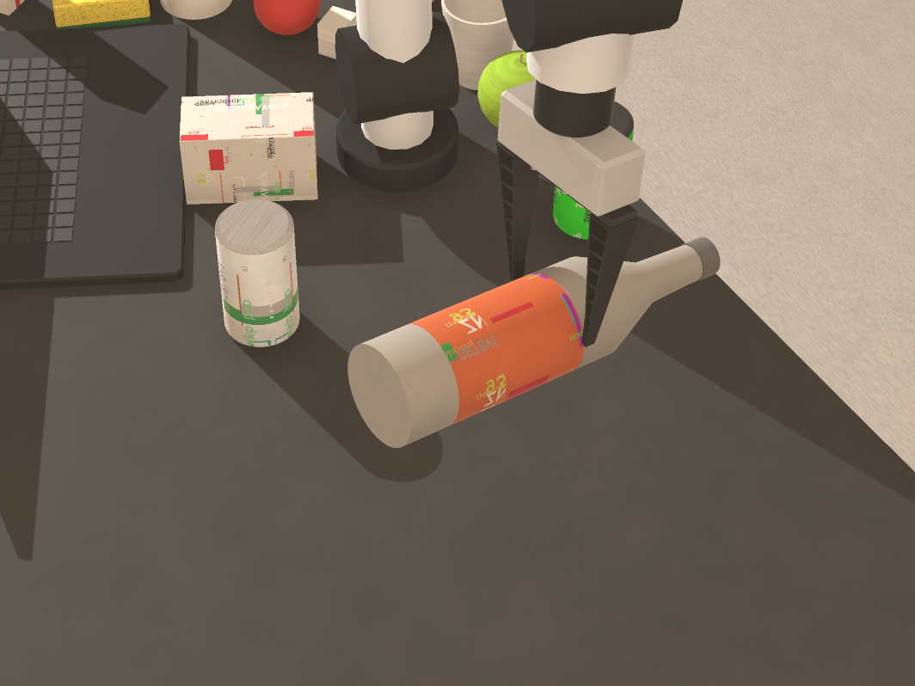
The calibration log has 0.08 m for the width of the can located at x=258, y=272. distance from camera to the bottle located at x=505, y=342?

1.72 m from the camera.

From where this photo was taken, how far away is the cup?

The depth is 2.39 m.

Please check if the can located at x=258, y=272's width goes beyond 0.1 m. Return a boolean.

False

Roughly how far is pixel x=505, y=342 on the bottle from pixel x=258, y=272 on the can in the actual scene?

It comes to 0.45 m.

